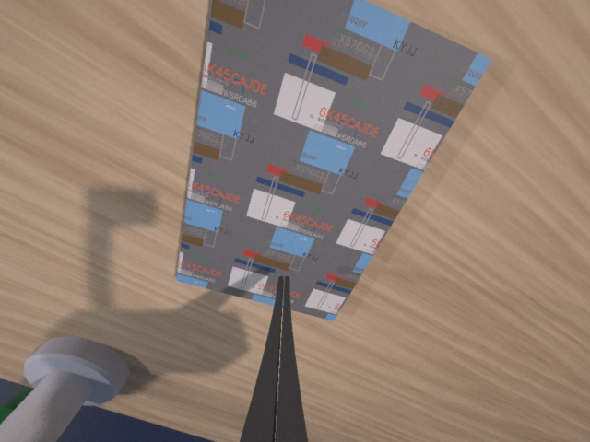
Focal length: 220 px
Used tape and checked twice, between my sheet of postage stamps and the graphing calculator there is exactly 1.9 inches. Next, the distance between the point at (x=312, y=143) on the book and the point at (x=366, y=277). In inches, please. 4.7 inches
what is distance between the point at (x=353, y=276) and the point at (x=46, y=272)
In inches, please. 10 inches
